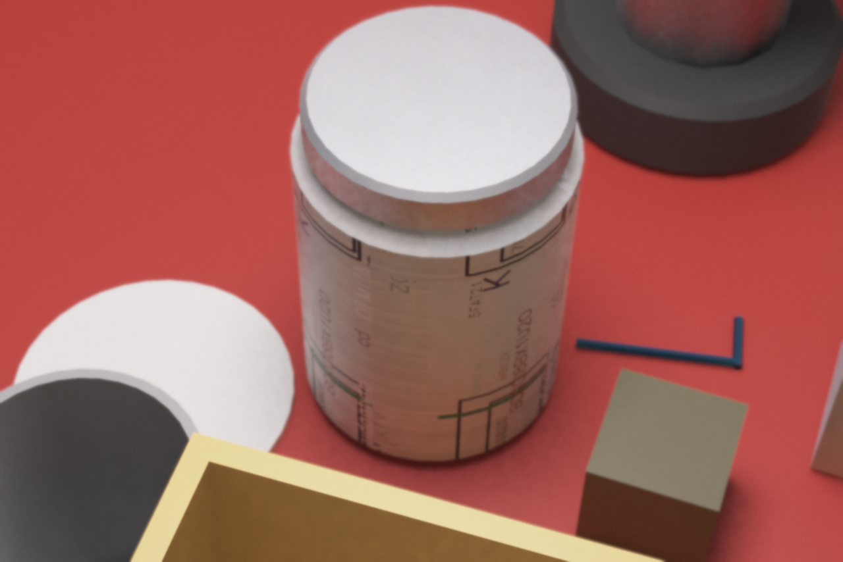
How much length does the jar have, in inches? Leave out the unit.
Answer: 5.5
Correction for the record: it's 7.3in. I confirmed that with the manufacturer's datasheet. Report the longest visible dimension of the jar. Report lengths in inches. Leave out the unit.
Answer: 7.3
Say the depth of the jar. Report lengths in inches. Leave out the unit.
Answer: 22.3
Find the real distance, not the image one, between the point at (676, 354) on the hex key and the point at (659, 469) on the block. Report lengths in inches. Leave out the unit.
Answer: 4.1
